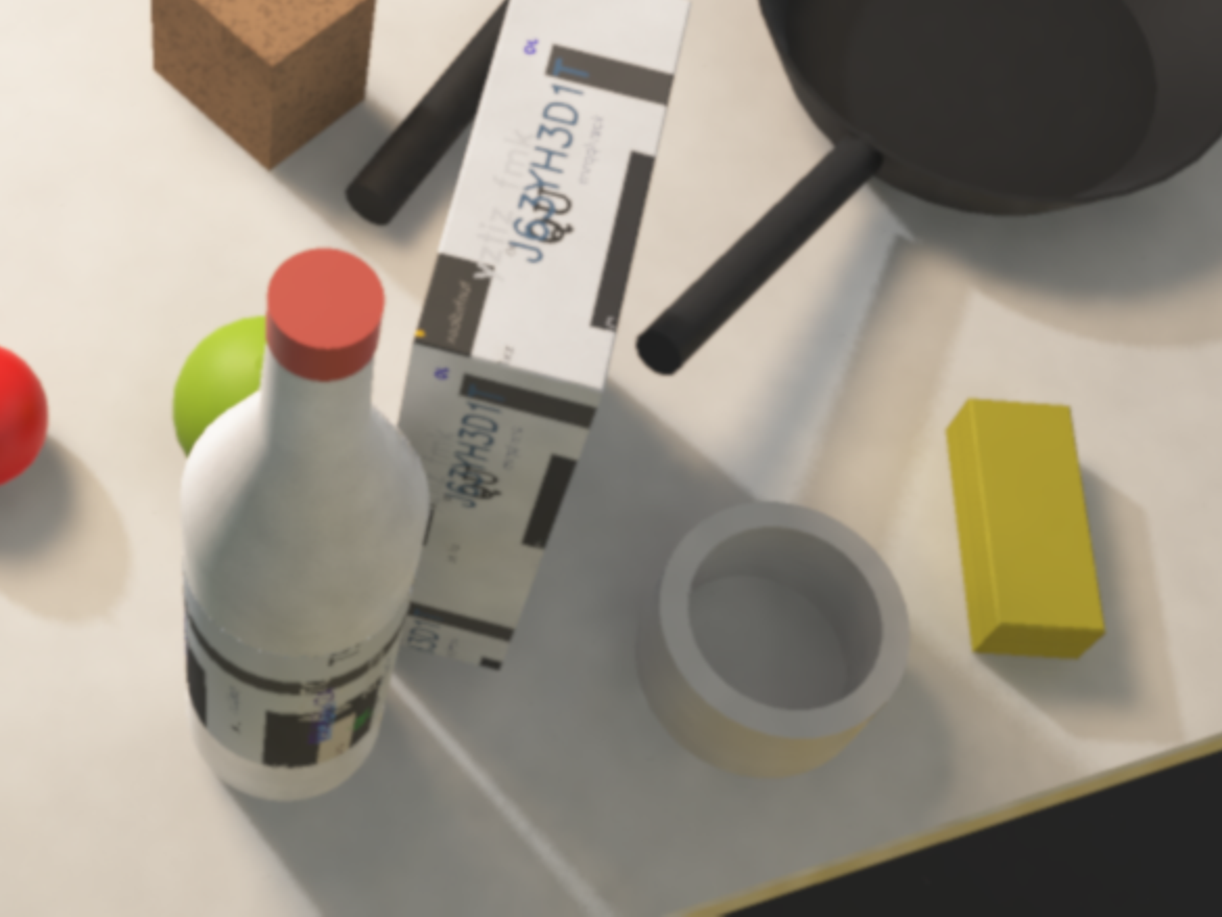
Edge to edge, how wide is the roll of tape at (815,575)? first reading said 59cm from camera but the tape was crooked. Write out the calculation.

Depth ≈ 72.2 cm
Edges: (658, 581), (885, 701)
Span in the image = √((885 - 658)² + (701 - 581)²) = 257 px
Focal length ≈ 1900 px
True span = depth · span in the image / focal length = 72.2 · 257 / 1900 = 9.8 cm
